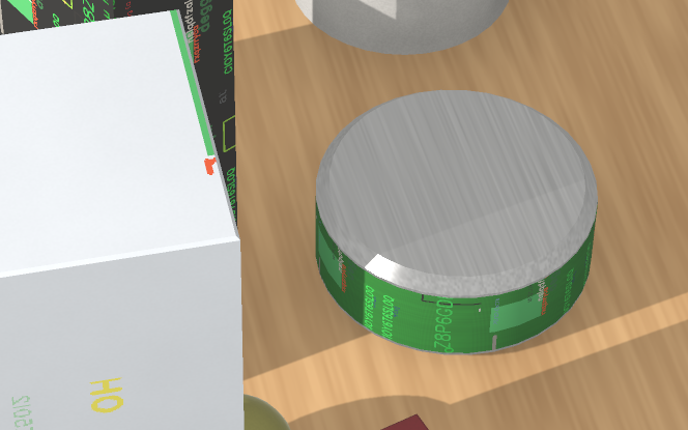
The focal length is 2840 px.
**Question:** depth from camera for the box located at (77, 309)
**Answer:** 61.2 cm

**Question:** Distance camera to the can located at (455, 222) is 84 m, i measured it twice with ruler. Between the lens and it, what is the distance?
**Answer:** 84 m can't be right. It looks like about 84.4 cm.

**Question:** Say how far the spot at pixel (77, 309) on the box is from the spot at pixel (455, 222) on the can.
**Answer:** 25 cm

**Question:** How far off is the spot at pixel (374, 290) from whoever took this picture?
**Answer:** 84 cm

